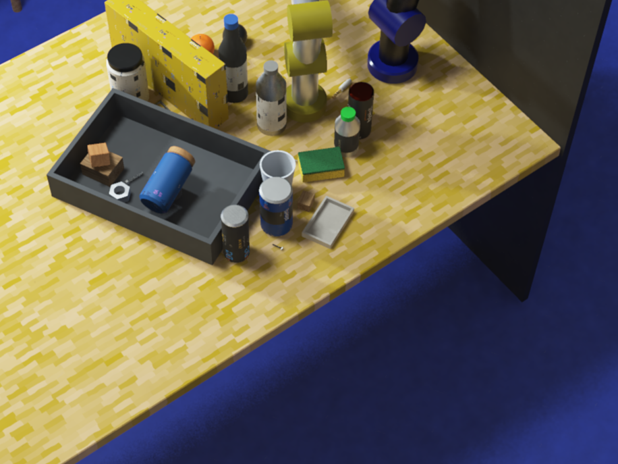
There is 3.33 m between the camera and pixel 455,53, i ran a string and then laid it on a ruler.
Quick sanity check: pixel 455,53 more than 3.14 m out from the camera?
yes

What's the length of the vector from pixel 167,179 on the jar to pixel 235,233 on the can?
0.23 m

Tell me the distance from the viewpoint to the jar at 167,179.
2.97 m

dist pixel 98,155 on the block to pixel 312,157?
0.49 m

